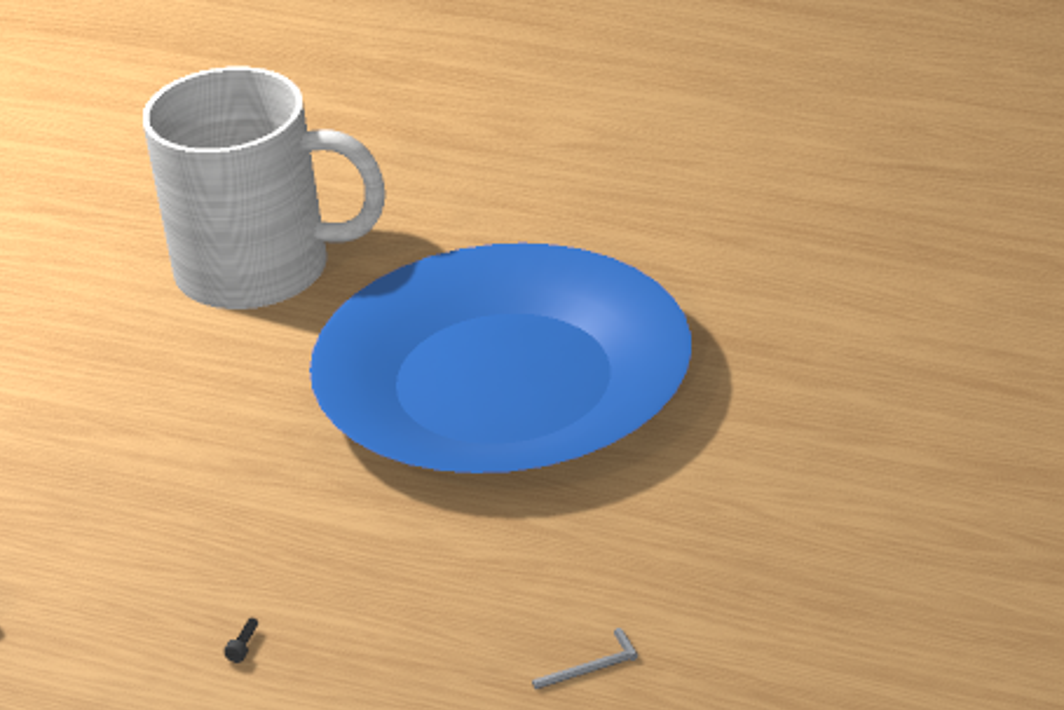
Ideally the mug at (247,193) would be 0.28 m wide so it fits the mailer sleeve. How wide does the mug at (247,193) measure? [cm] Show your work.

Distance from the camera ~ 135.3 cm
Endpoints: (161, 202), (372, 160)
Apparent span = sqrt((372 - 161)**2 + (202 - 160)**2) = 215 px
Focal length ~ 2790 px
True span = distance from the camera * apparent span / focal length = 135.3 * 215 / 2790 = 10.4 cm
